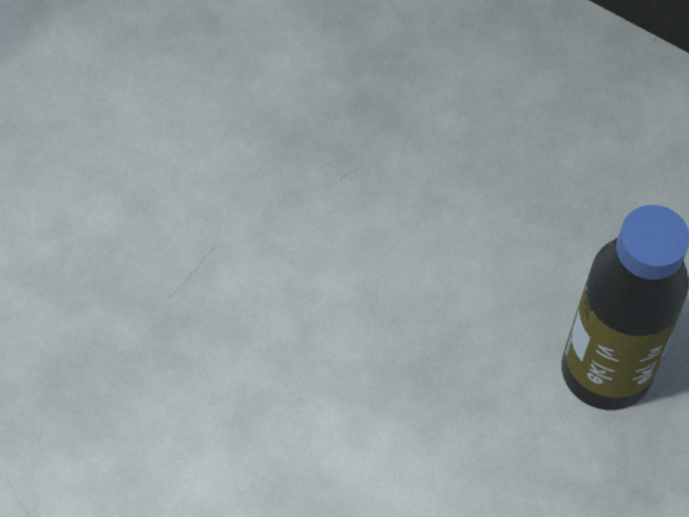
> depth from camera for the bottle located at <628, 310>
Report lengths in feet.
The bottle located at <628, 310> sits about 4 feet away.
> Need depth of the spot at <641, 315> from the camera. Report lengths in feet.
It's 4 feet away.
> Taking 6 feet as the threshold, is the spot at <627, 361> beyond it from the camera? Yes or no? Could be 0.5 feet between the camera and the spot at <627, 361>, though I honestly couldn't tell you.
no
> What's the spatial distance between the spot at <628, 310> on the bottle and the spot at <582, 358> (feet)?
My estimate is 0.2 feet.
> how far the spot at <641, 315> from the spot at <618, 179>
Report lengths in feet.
Roughly 0.5 feet.
